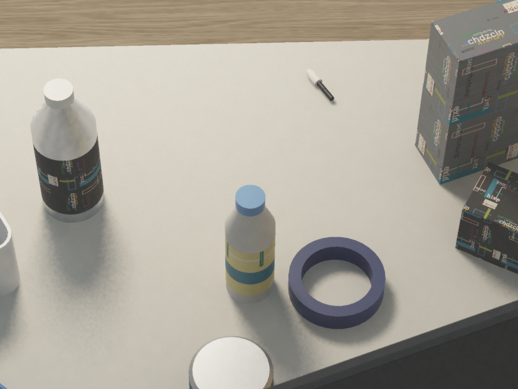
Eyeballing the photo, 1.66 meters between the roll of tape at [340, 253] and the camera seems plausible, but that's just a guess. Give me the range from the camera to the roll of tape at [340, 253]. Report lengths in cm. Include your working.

True size: about 10.1 cm
Edges: (288, 276), (384, 288)
Apparent size = sqrt((384 - 288)^2 + (288 - 276)^2) = 97 px
Focal length: about 1580 px
Depth = focal length * true size / apparent size = 1580 * 10.1 / 97 = 164.5 cm
